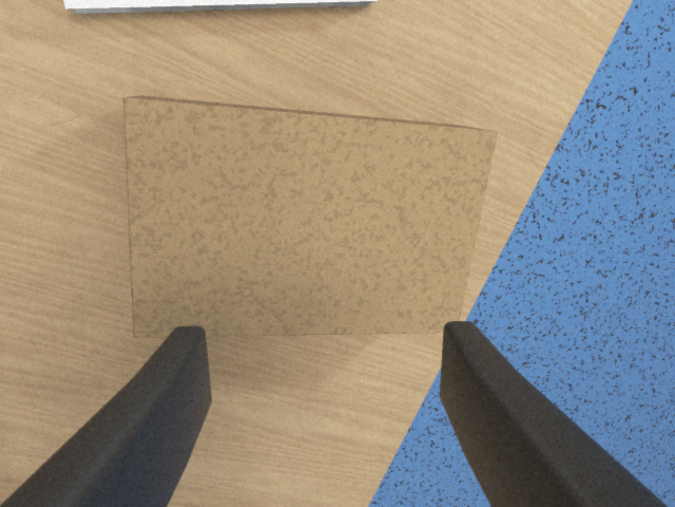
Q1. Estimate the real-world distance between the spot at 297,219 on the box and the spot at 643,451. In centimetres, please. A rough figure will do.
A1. 199 centimetres.

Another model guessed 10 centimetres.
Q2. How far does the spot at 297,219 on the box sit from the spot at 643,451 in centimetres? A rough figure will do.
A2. 199 centimetres.

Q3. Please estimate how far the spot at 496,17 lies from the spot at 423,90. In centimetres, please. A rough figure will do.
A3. 6 centimetres.

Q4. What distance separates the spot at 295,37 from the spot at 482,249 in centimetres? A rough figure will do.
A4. 17 centimetres.

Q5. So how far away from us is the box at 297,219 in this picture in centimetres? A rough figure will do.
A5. 23 centimetres.

